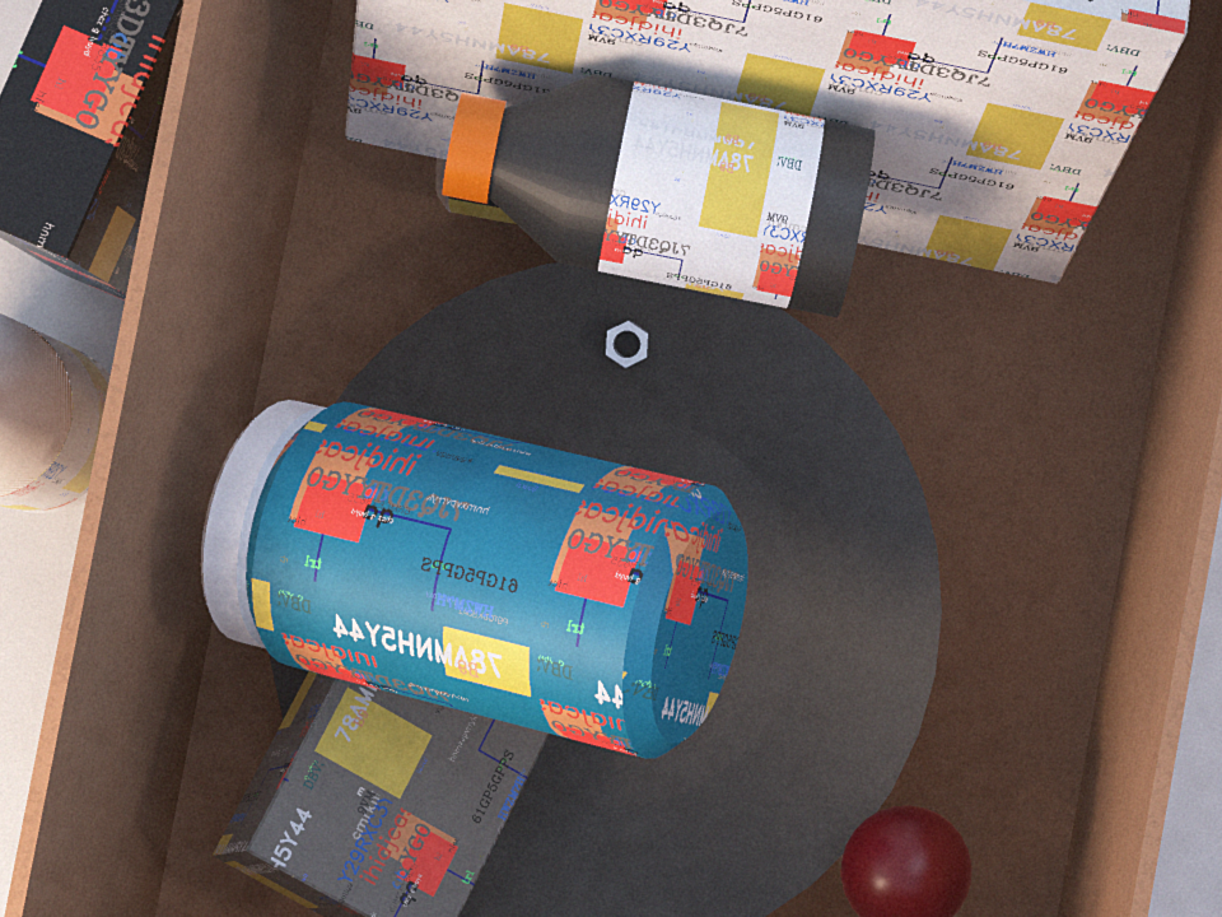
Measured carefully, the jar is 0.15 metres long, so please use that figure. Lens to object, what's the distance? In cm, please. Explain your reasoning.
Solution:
Physical size = 15.0 cm, as given
Edges: (208, 504), (738, 636)
Size in the image = sqrt((738 - 208)**2 + (636 - 504)**2) = 546 px
Focal length ~ 3530 px
Depth = focal length * physical size / size in the image = 3530 * 15.0 / 546 = 97.0 cm
